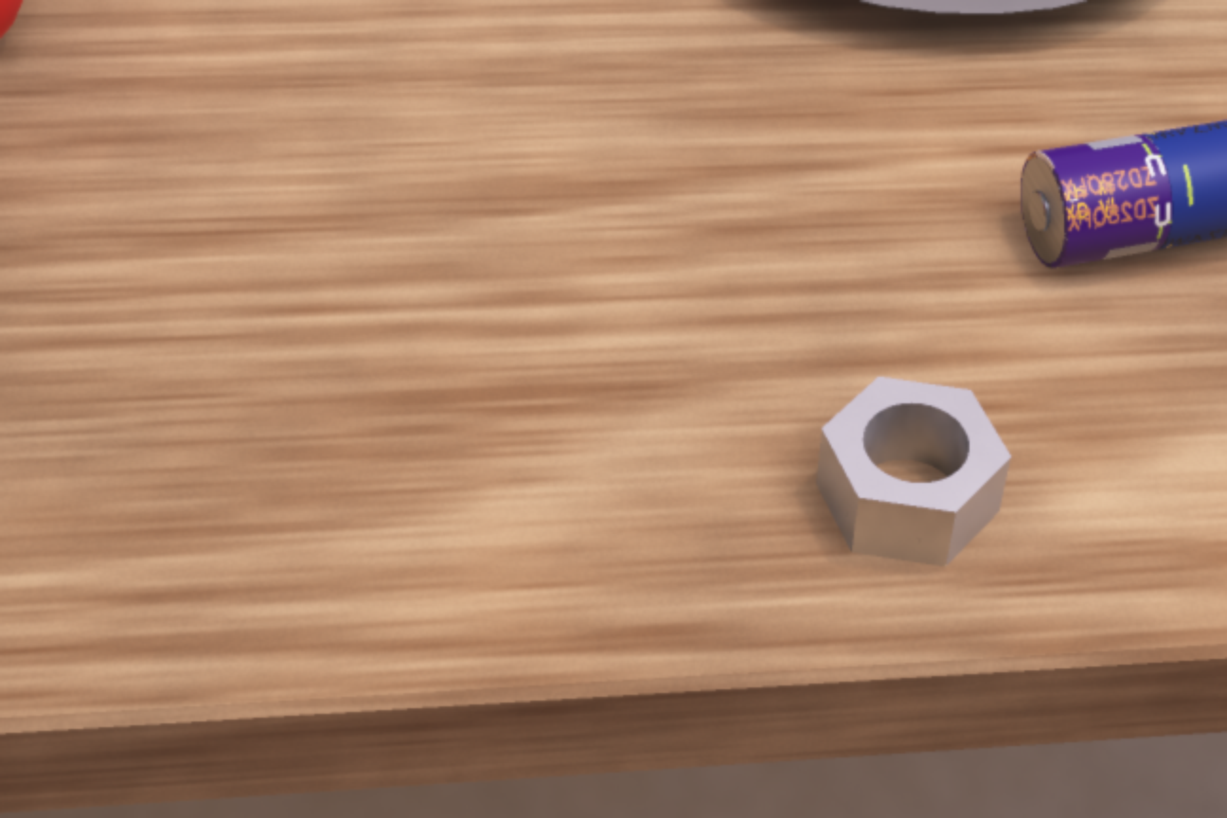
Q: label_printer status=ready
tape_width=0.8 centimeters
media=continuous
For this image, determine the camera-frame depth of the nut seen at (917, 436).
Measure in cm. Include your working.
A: Physical size ≈ 3.6 cm
Edge pixels: (818, 457), (1003, 485)
Size in the image = √((1003 - 818)² + (485 - 457)²) = 187 px
Focal length ≈ 1990 px
Distance from the camera = focal length × physical size / size in the image = 1990 × 3.6 / 187 = 38.3 cm
